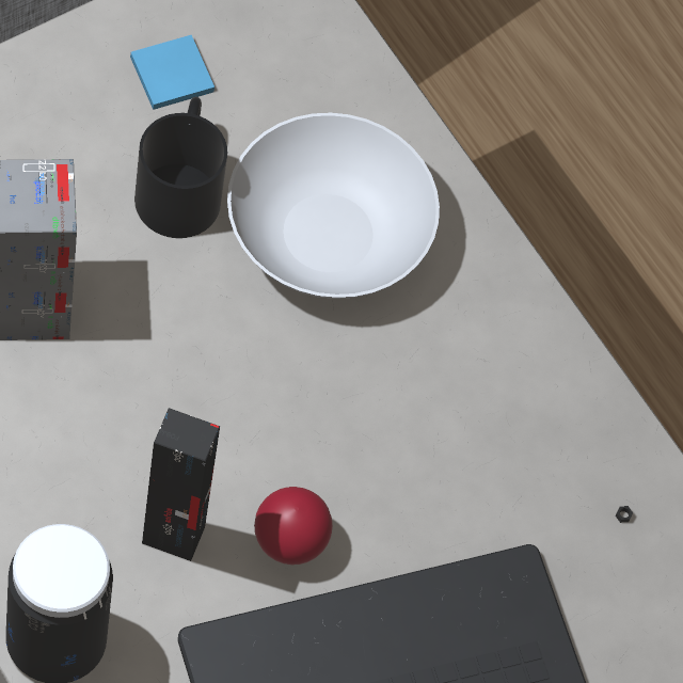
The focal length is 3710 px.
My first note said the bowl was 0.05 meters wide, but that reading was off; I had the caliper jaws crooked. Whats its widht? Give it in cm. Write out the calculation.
Depth ≈ 329.7 cm
Edges: (227, 205), (439, 205)
Size in pixels = 439 - 227 = 212 px
Real size = depth · size in pixels / focal length = 329.7 · 212 / 3710 = 18.8 cm
